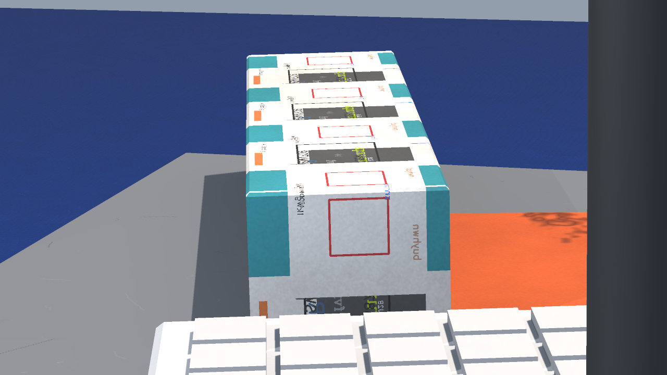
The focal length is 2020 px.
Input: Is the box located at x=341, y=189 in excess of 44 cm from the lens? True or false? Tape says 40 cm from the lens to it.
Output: false
